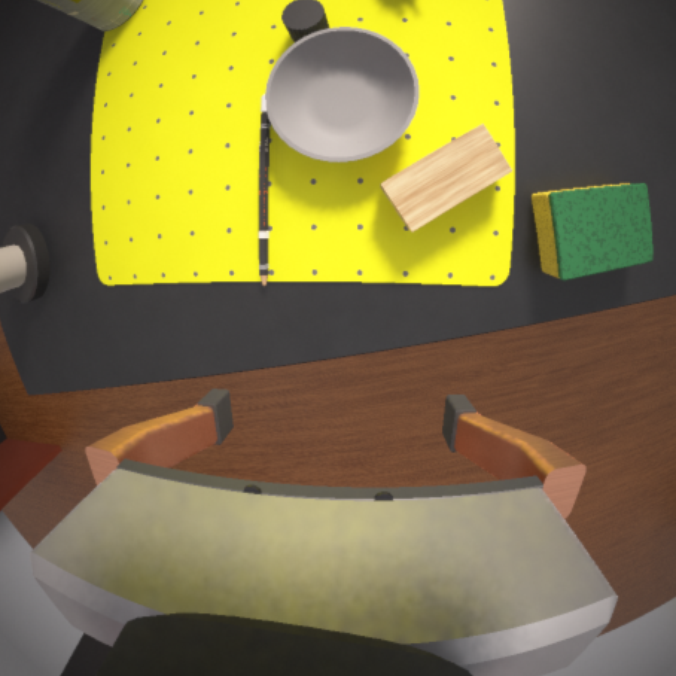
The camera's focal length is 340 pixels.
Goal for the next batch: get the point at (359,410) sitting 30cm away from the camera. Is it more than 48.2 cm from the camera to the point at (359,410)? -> Yep.
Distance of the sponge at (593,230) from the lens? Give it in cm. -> 18.1
